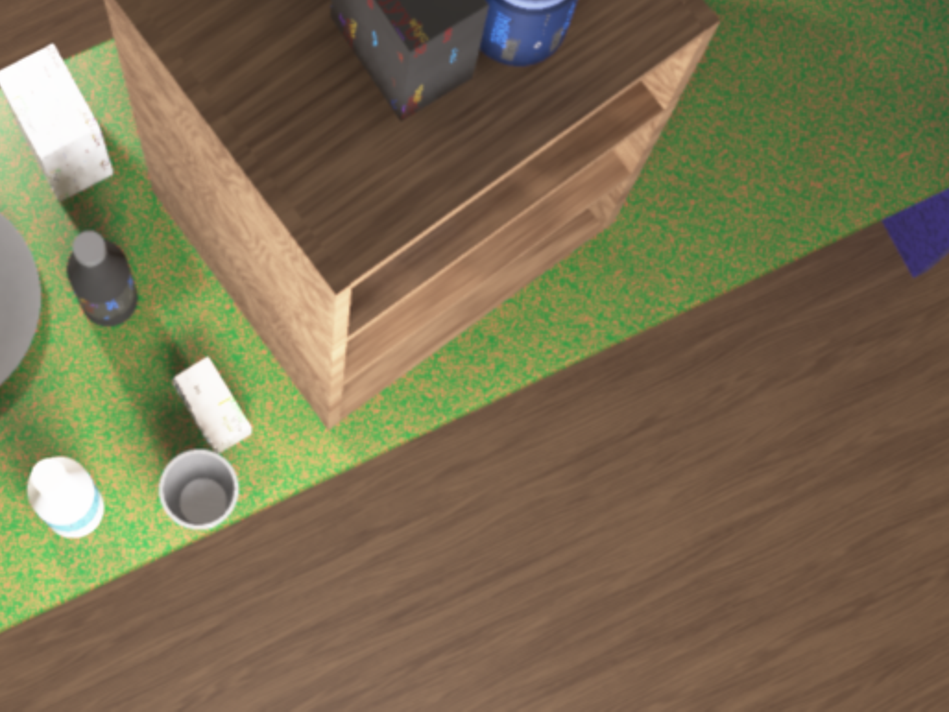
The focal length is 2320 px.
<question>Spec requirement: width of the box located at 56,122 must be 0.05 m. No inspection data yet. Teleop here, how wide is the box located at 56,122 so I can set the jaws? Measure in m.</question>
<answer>0.07</answer>
